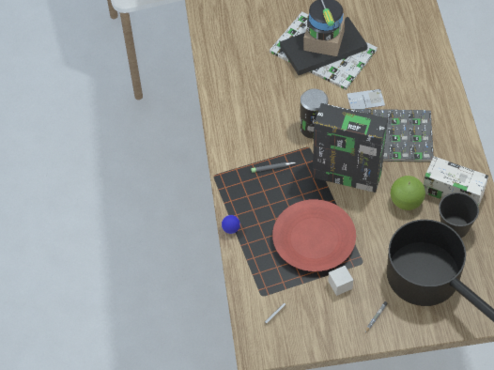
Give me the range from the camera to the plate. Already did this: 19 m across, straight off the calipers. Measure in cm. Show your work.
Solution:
19 m can't be right, so I'll go by the picture.
Actual size ≈ 18.9 cm
Opposite edges: (272, 235), (355, 235)
Apparent size = 355 - 272 = 83 px
Focal length ≈ 1150 px
Distance = focal length · actual size / apparent size = 1150 · 18.9 / 83 = 261.9 cm
